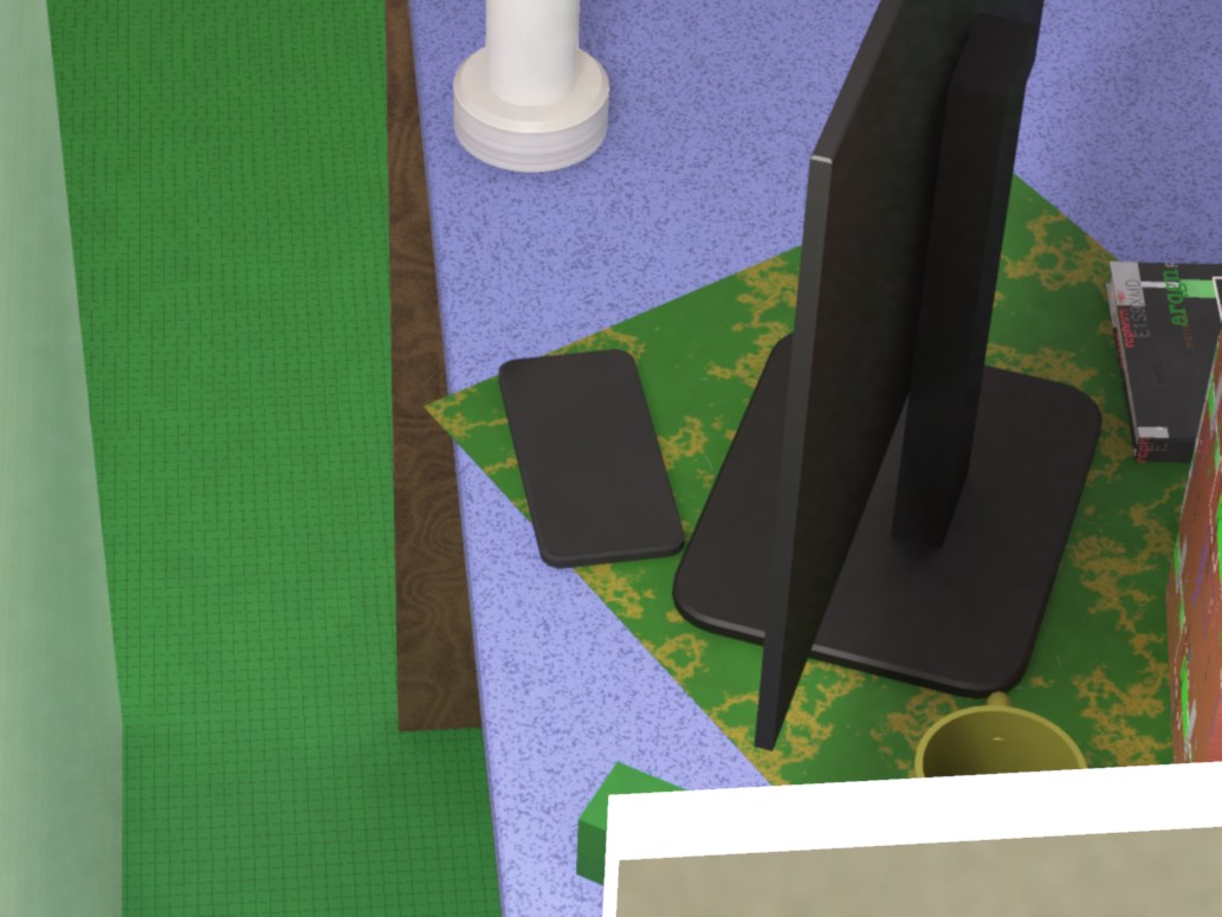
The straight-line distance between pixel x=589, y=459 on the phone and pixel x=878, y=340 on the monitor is 0.27 metres.
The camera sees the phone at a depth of 1.61 metres.
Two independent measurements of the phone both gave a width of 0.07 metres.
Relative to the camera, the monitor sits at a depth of 1.34 metres.
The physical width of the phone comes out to 0.07 metres.
